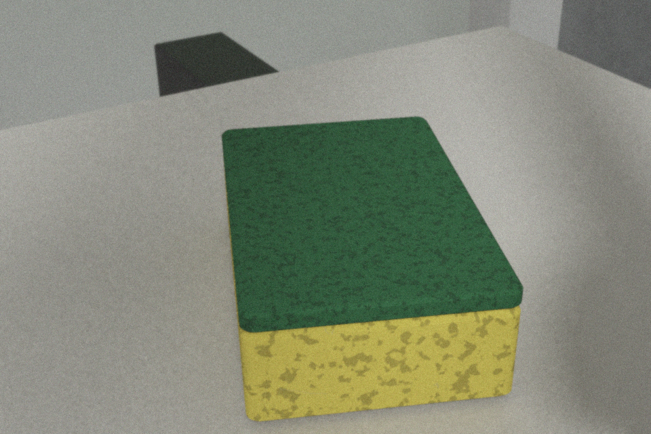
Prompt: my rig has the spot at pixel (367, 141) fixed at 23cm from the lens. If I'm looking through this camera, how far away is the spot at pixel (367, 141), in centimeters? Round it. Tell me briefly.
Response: 23cm from the camera.

